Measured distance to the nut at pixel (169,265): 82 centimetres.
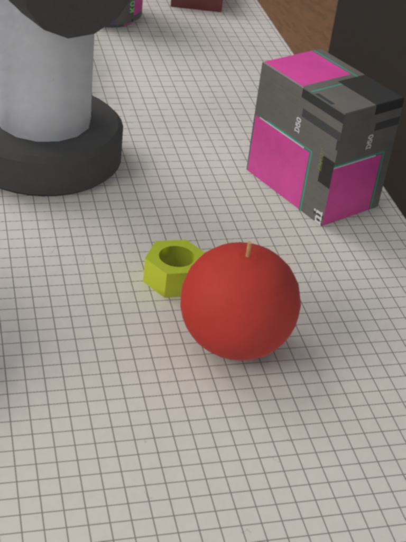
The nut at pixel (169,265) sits 82 centimetres from the camera.
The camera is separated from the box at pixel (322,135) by 90 centimetres.
